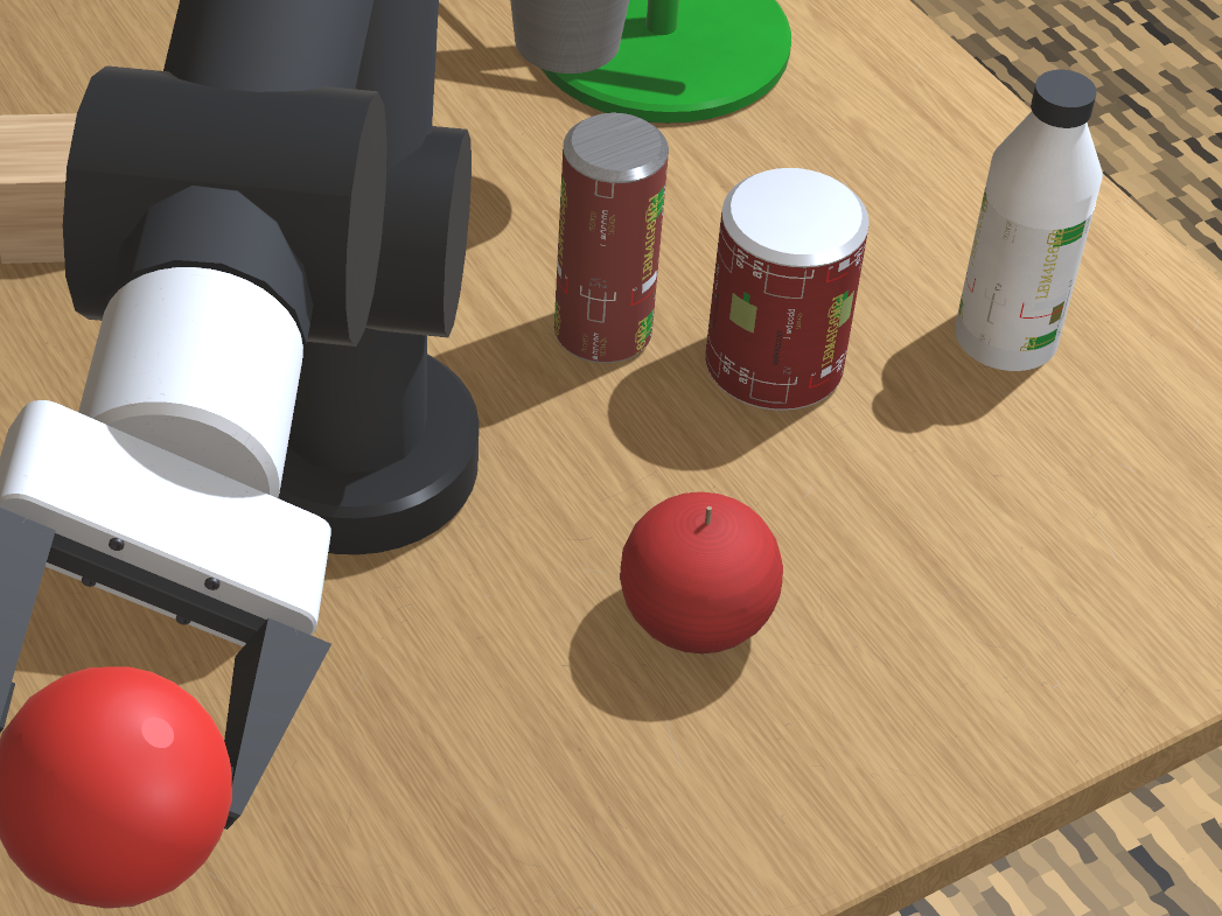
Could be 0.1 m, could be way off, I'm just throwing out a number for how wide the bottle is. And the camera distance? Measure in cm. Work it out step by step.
Physical size ≈ 5.5 cm
Endpoints: (981, 206), (1087, 233)
Size in pixels = sqrt((1087 - 981)^2 + (233 - 206)^2) = 109 px
Focal length ≈ 2390 px
Distance = focal length * physical size / size in pixels = 2390 * 5.5 / 109 = 120.6 cm
